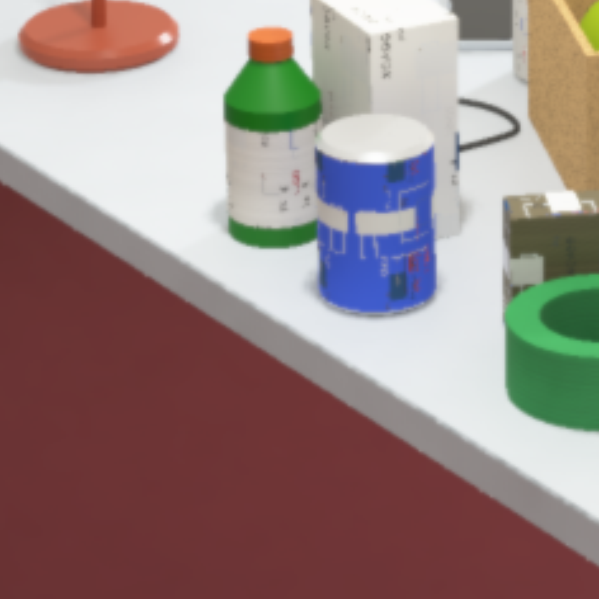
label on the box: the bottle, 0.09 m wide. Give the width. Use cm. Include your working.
True size: about 9.0 cm (from the question)
Answer: 9.0 cm
